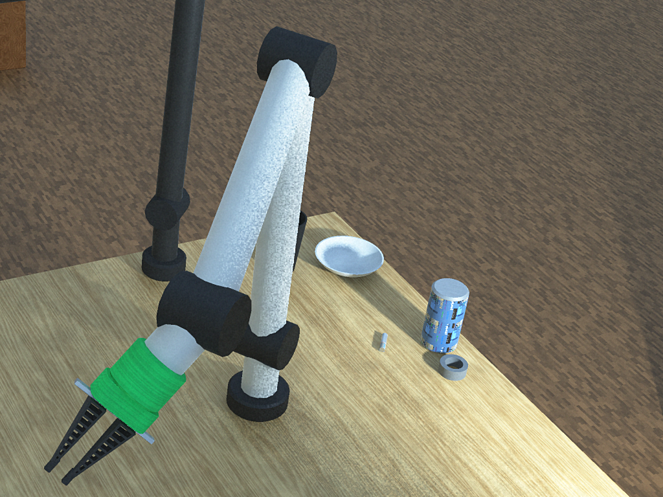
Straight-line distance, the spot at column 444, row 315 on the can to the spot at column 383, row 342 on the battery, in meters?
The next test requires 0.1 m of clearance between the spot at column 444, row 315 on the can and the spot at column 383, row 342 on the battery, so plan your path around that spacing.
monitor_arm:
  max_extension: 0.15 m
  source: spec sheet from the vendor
0.12
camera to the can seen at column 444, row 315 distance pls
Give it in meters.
2.1
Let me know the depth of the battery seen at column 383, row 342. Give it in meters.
2.14
